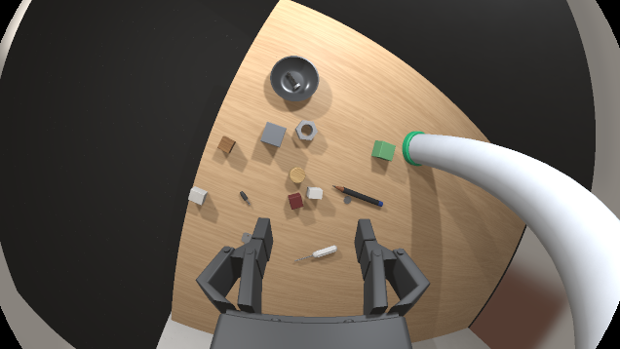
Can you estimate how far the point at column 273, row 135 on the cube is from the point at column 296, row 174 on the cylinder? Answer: Roughly 9.4 centimeters.
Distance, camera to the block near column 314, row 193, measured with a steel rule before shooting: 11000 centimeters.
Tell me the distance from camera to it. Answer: I think there's been a mix-up: it looks like 43.1 centimeters, not 11000 centimeters.
